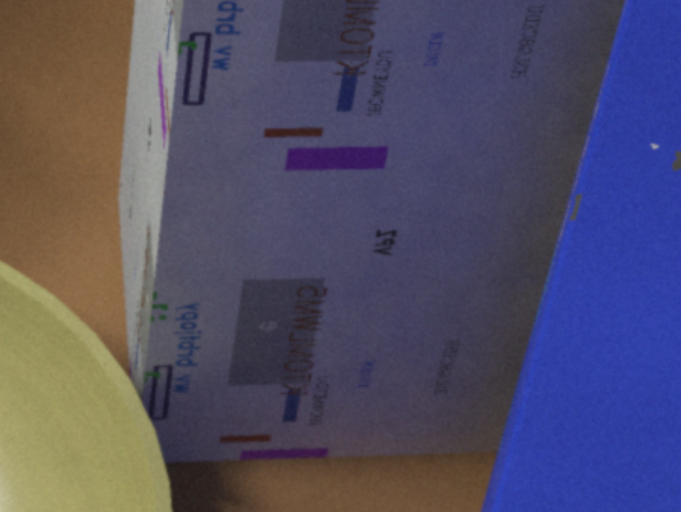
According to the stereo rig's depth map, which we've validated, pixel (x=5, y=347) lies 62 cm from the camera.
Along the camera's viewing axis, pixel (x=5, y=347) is 62 cm out.
